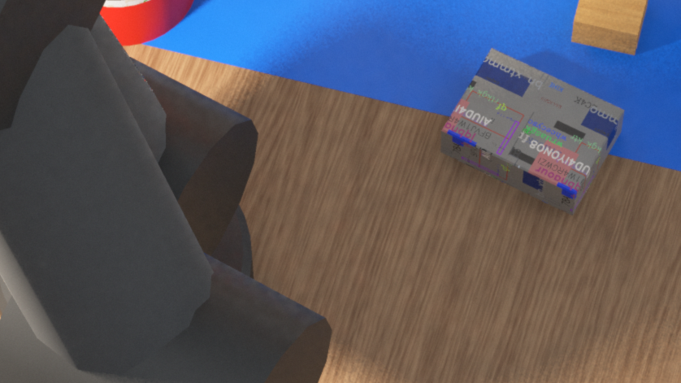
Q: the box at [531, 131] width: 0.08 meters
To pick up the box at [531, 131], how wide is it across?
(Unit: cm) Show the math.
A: Physical span ~ 8.0 cm (given)
Answer: 8.0 cm
